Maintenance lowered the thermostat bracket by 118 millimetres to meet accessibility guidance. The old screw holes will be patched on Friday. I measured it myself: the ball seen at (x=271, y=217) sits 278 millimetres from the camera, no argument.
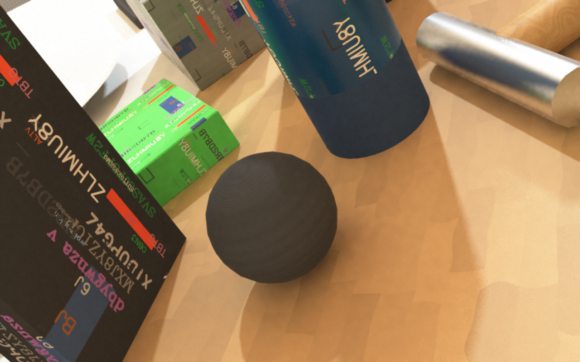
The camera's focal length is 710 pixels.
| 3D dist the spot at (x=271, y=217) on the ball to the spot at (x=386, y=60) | 104 millimetres |
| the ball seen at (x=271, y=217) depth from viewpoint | 278 millimetres |
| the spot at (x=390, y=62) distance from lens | 335 millimetres |
